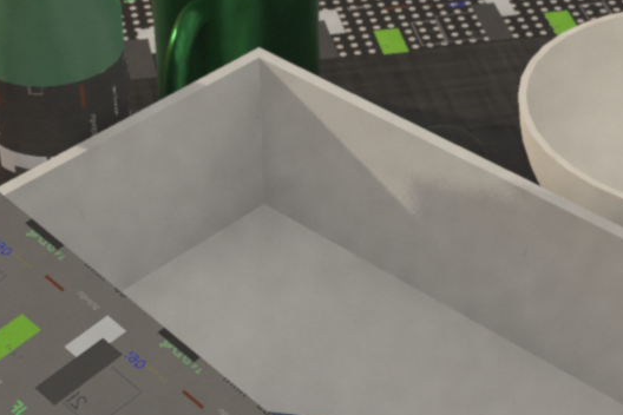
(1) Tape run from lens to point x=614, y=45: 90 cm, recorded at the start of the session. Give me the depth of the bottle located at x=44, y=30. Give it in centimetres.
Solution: 75.6
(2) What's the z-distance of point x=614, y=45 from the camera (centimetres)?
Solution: 90
